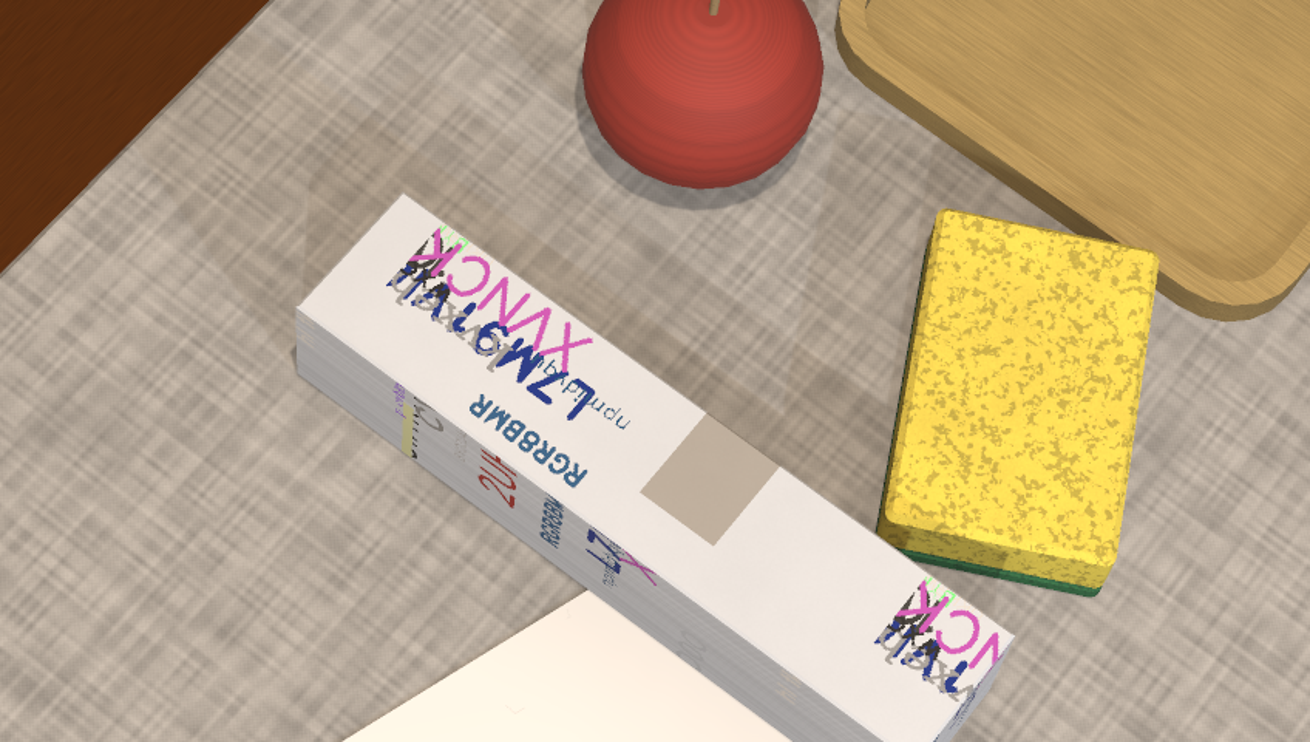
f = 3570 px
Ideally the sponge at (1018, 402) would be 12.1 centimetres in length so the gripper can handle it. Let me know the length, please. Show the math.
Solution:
Distance from the camera ≈ 99.3 cm
Edges: (990, 576), (1051, 229)
Apparent span = √((1051 - 990)² + (576 - 229)²) = 352 px
True span = distance from the camera · apparent span / focal length = 99.3 · 352 / 3570 = 9.8 cm
